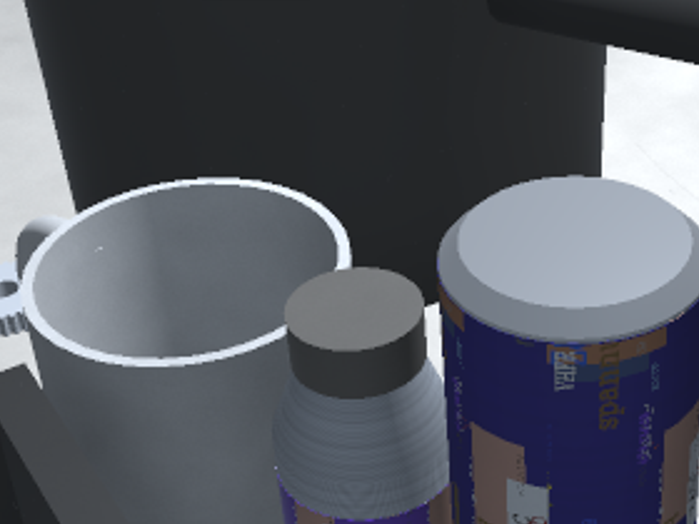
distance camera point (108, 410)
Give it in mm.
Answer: About 382 millimetres
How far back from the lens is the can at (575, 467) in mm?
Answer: About 299 millimetres
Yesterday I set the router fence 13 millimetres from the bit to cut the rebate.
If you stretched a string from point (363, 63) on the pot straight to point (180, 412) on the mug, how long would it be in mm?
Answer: About 129 millimetres
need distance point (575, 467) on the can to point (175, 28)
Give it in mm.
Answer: About 211 millimetres
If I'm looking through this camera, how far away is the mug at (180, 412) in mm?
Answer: About 378 millimetres
